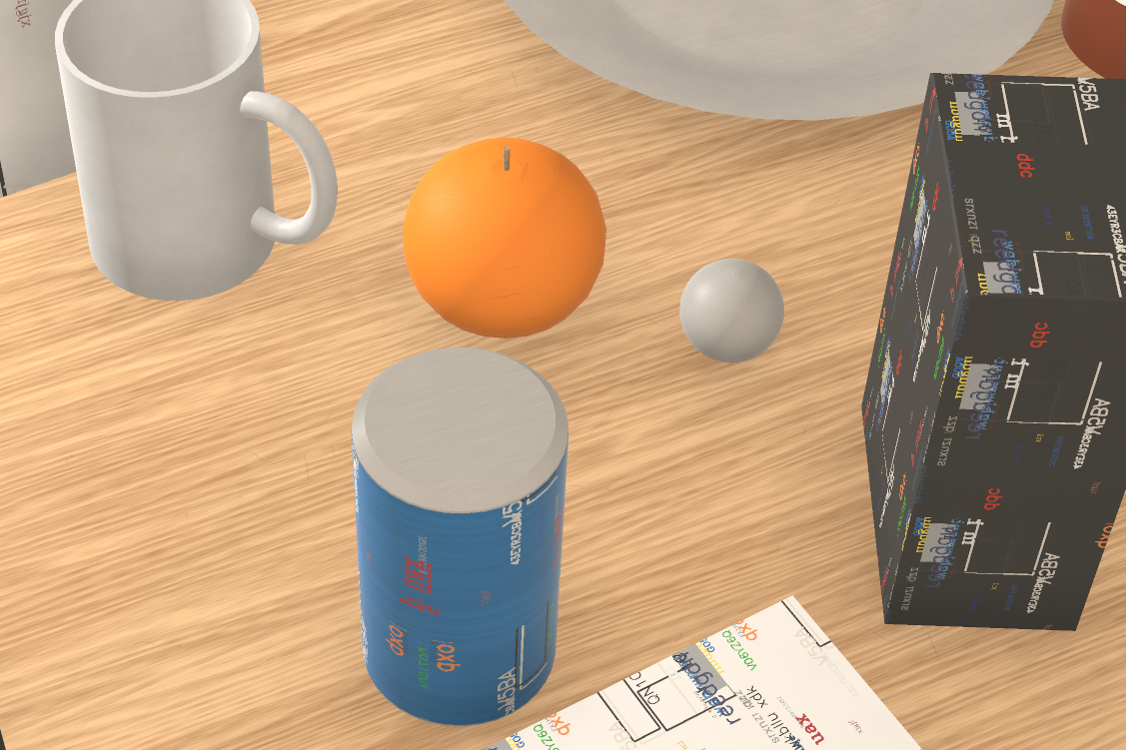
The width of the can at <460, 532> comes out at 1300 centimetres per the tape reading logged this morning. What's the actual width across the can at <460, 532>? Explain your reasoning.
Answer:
1300 centimetres can't be right, so I'll go by the picture.
Depth ≈ 68.4 cm
Edge pixels: (357, 537), (562, 537)
Size in pixels = 562 − 357 = 205 px
Focal length ≈ 2200 px
Real size = depth × size in pixels / focal length = 68.4 × 205 / 2200 = 6.4 cm
